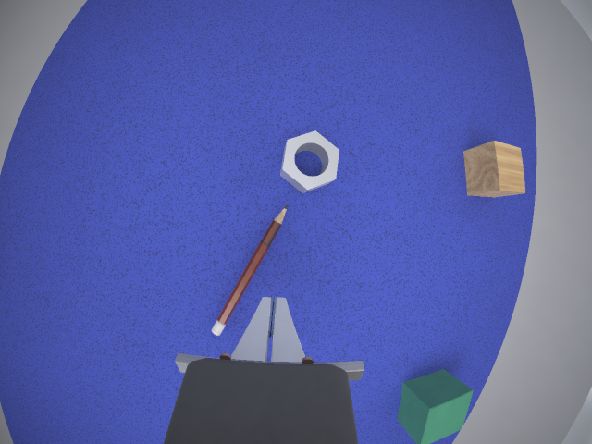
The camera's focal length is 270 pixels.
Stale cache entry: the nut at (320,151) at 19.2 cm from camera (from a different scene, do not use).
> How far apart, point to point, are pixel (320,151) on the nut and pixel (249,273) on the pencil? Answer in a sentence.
It comes to 10.4 cm.
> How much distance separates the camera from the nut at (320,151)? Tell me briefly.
19.5 cm.
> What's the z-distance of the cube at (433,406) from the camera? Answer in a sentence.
The camera is 16.7 cm from the cube at (433,406).
